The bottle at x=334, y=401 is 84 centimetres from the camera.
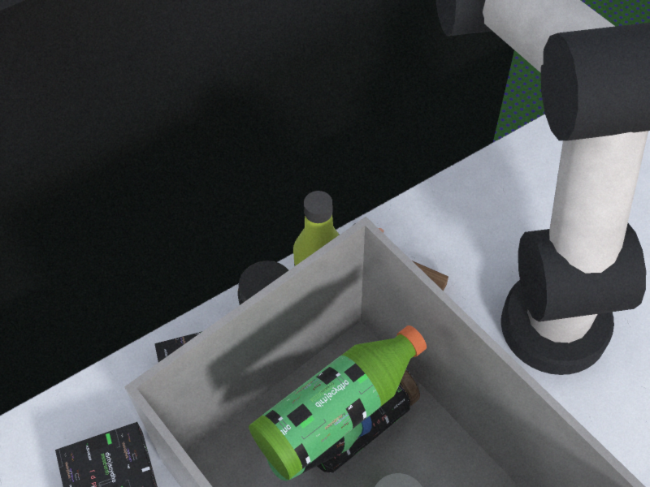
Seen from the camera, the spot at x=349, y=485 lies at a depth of 101 centimetres.
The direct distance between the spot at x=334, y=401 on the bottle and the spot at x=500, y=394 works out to 18 centimetres.
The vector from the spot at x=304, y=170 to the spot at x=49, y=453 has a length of 61 centimetres.
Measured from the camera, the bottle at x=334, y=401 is 84 centimetres away.
